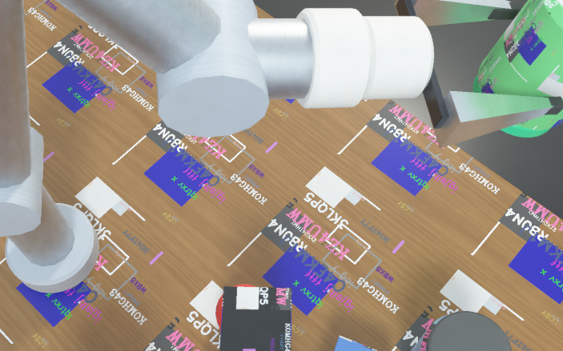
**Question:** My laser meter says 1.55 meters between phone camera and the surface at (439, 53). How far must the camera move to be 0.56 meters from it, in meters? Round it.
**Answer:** It works out to 0.99 meters.

